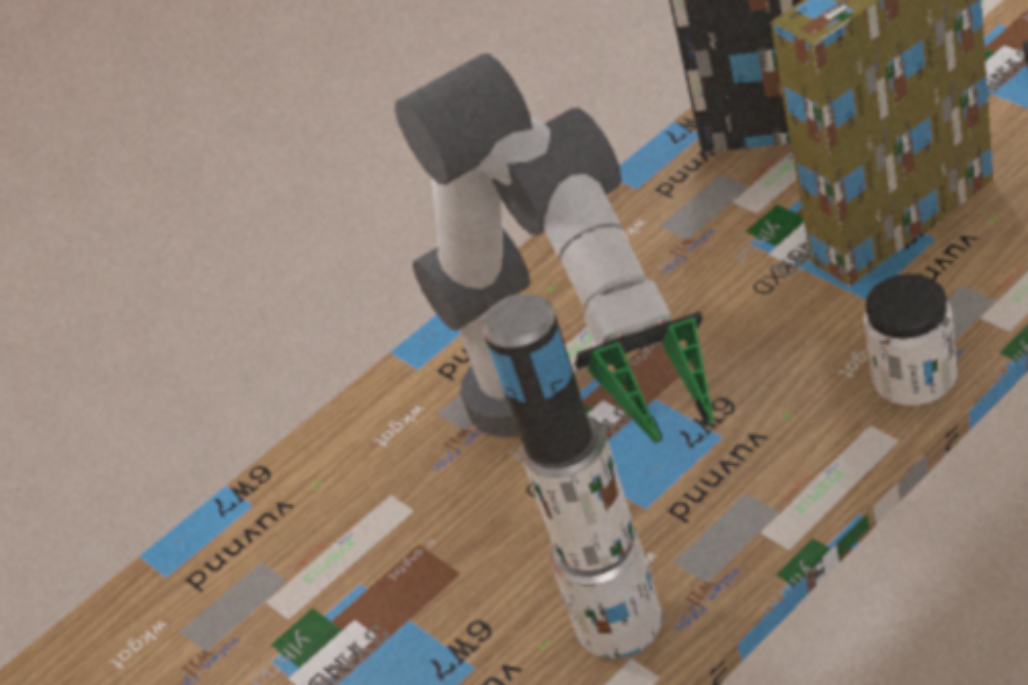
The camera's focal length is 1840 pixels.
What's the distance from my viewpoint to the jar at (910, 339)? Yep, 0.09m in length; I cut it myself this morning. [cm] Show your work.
Actual span ≈ 9.0 cm (your figure)
Endpoints: (901, 276), (919, 402)
Span in the image = √((919 - 901)² + (402 - 276)²) = 127 px
Distance from the camera = focal length · actual span / span in the image = 1840 · 9.0 / 127 = 130.4 cm
